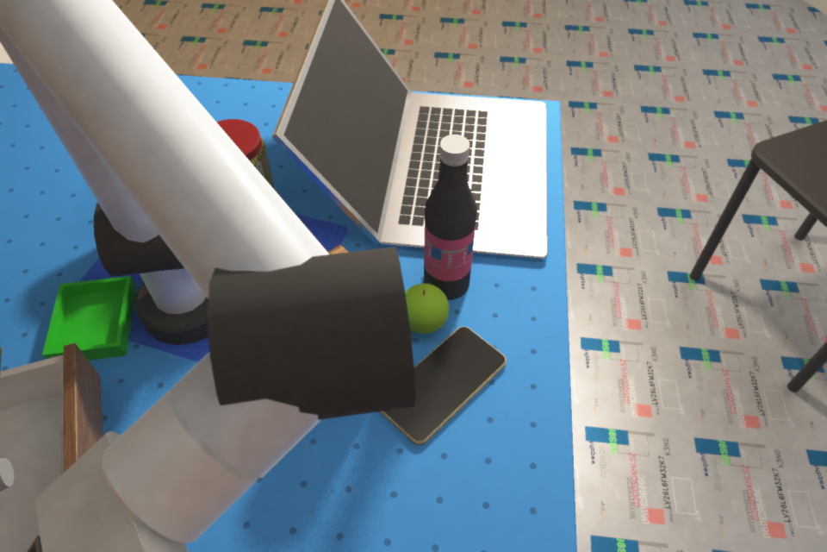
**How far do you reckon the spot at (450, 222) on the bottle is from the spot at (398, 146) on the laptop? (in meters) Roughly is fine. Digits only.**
0.31

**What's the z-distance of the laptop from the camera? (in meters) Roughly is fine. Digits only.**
0.99

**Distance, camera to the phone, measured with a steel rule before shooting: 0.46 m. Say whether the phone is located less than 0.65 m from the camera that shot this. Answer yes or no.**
Yes.

